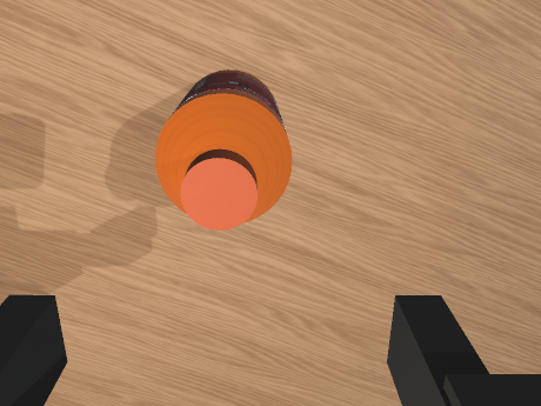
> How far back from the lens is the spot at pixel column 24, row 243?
Approx. 13.6 in.
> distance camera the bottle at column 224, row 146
Approx. 7.8 in.
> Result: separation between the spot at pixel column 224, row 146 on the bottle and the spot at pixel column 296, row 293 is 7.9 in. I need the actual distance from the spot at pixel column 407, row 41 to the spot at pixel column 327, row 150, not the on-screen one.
Approx. 3.3 in.
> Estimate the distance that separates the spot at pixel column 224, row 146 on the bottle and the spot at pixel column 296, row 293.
7.9 in.
